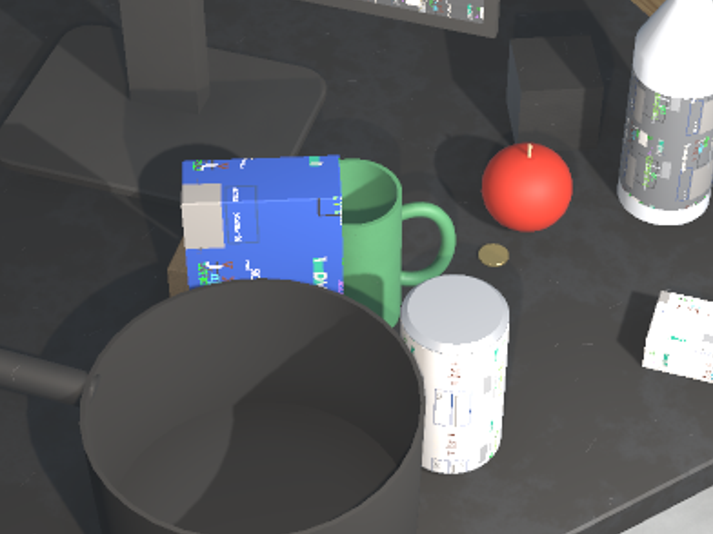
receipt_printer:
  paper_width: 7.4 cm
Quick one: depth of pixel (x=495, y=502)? approximately 121.9 cm
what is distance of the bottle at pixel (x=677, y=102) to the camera approximately 130.8 cm
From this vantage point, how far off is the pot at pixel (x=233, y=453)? approximately 124.3 cm
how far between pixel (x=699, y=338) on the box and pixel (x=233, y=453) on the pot approximately 31.5 cm
